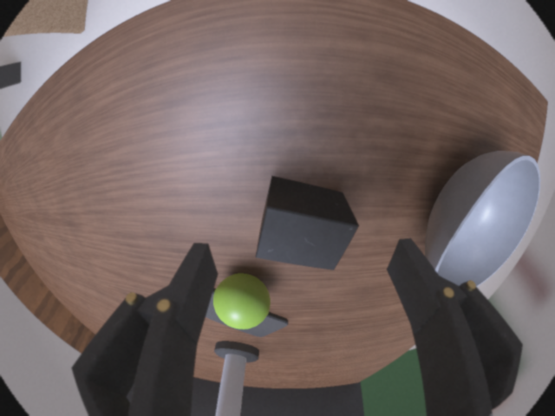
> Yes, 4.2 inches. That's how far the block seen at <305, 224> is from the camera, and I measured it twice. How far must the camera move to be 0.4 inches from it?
3.8 inches
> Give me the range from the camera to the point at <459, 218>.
3.3 inches
